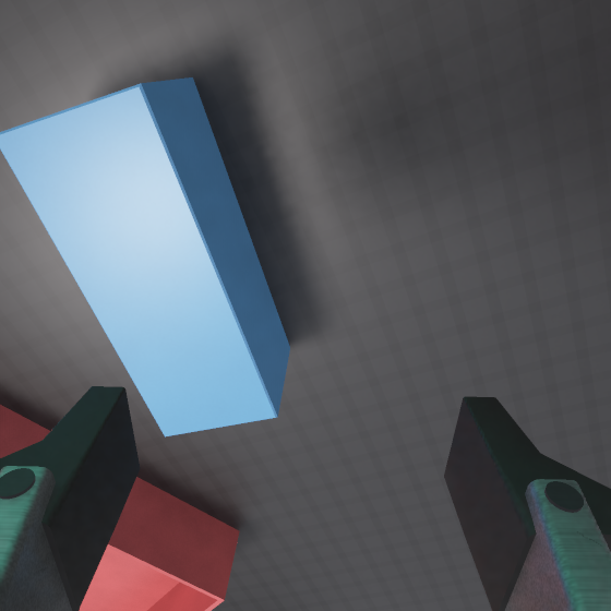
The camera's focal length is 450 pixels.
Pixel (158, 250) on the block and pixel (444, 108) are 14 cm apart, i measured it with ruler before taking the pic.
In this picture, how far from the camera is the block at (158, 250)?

17.9 cm

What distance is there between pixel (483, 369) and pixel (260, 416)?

13.8 cm

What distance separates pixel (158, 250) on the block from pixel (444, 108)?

14 cm

